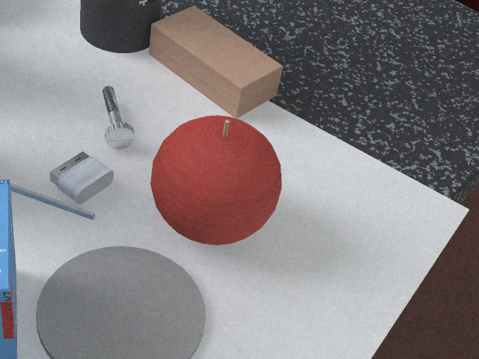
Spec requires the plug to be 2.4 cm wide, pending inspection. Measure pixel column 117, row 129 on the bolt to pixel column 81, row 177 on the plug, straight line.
4.4 cm.
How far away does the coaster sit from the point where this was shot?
42.5 cm.
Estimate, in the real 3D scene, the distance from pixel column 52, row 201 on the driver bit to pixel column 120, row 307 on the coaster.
8.7 cm.
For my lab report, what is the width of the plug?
3 cm.
